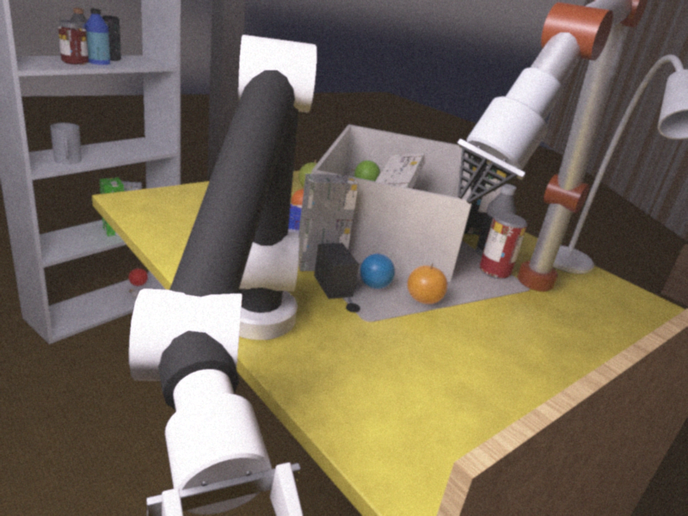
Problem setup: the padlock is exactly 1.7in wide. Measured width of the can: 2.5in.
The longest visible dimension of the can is 5.3in.
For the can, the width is 2.5in.
